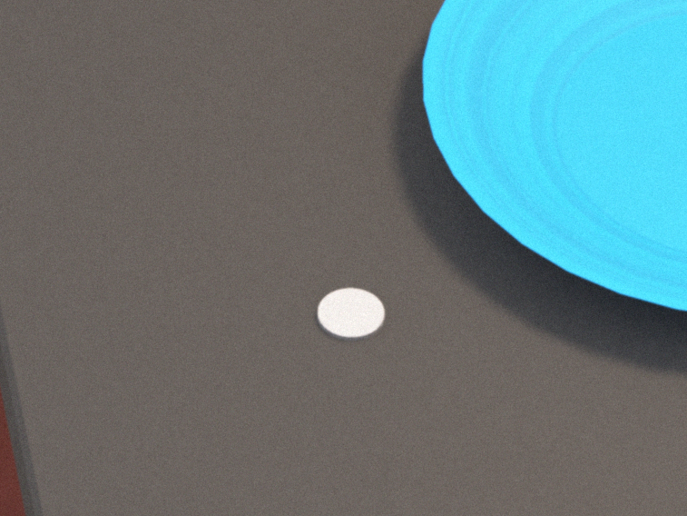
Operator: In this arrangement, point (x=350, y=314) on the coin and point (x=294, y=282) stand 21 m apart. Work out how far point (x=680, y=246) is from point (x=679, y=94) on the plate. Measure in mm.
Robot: 64 millimetres.
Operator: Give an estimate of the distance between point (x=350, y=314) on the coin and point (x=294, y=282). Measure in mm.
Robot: About 21 millimetres, going by the photo. Is 21 m a typo?
